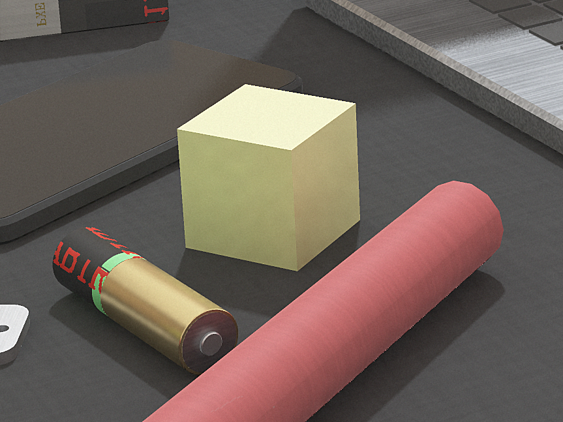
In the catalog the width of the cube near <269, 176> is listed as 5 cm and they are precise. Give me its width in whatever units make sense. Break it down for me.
Real span ≈ 5.0 cm (your figure)
There's nothing to calculate: the width is 5.0 cm.
